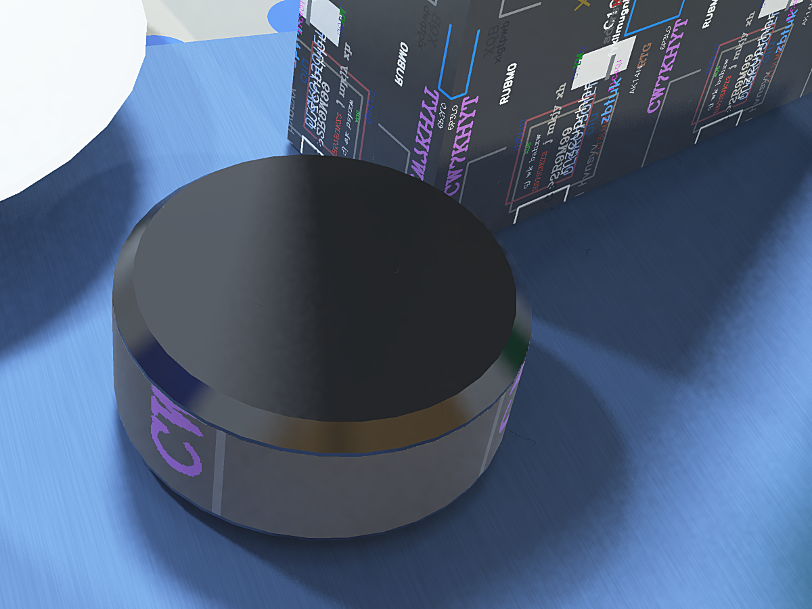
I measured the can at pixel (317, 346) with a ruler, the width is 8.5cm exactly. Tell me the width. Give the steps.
Physical size: about 8.5 cm (as stated)
There's nothing to calculate: the width is 8.5 cm.
